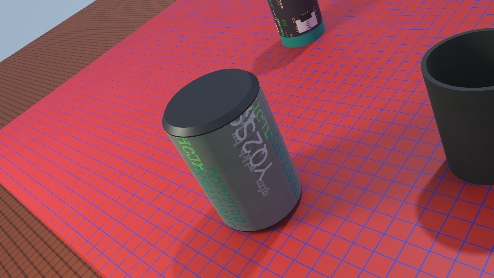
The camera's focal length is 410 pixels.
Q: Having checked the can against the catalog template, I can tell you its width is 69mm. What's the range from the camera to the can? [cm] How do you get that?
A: True size = 6.9 cm, as given
Endpoints: (190, 170), (280, 132)
Apparent size = sqrt((280 - 190)^2 + (170 - 132)^2) = 98 px
Distance from the camera = focal length * true size / apparent size = 410 * 6.9 / 98 = 28.9 cm
